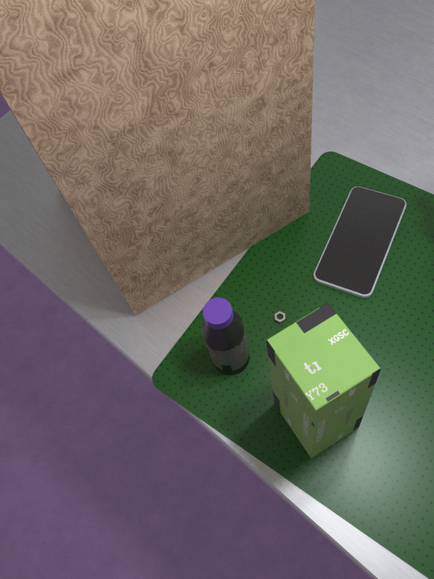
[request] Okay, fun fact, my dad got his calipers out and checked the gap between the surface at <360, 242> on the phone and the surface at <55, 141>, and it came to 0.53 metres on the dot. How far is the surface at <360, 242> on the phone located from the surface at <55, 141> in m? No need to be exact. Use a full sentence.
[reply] A straight line from the surface at <360, 242> on the phone to the surface at <55, 141> would be 0.53 metres long.
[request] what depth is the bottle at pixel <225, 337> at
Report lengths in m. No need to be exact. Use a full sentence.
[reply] The camera is separated from the bottle at pixel <225, 337> by 0.73 metres.
